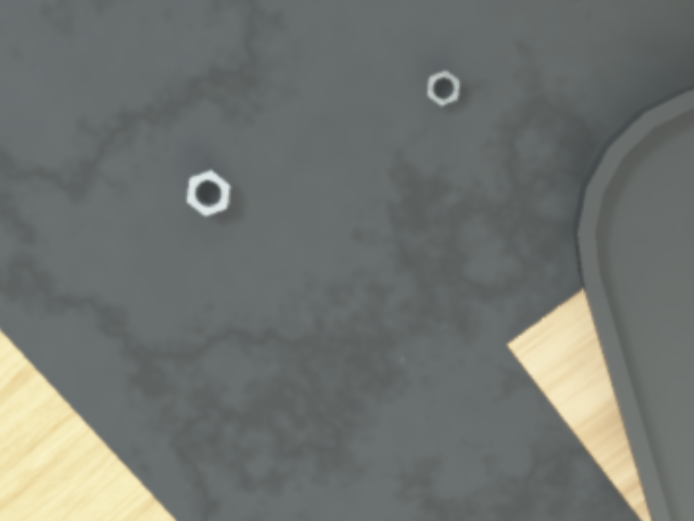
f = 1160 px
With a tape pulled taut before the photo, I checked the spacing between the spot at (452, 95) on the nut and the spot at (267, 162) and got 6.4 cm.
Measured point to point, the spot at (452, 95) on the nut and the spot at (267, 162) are 6.4 cm apart.
